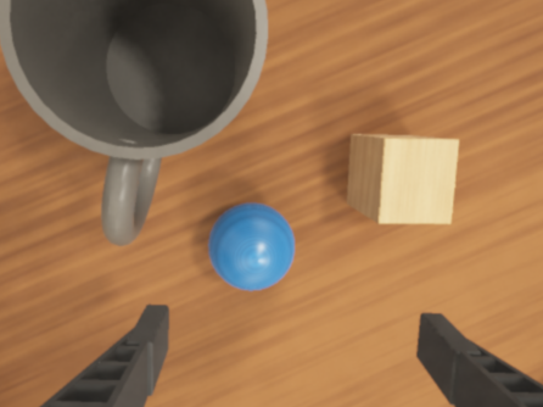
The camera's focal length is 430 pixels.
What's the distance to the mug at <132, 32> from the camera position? Somewhere near 193 mm.
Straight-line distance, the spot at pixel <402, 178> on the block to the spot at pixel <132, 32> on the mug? Roughly 139 mm.
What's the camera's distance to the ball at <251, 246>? Around 184 mm.
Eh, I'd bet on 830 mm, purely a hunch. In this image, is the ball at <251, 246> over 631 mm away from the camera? Nope
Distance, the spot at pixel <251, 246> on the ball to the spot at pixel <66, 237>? They're about 99 mm apart.
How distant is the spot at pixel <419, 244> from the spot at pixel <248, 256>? roughly 105 mm
